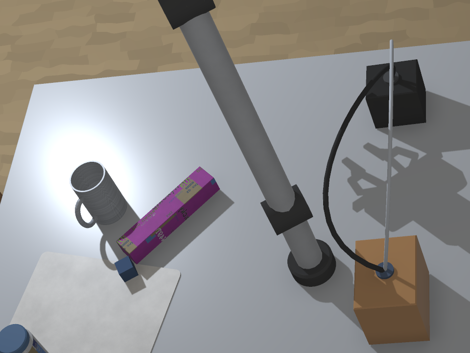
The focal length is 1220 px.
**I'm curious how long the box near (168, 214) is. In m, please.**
approx. 0.21 metres

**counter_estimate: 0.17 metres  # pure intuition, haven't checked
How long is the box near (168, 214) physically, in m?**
approx. 0.21 metres

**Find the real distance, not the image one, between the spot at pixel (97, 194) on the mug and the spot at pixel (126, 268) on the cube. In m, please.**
approx. 0.15 metres

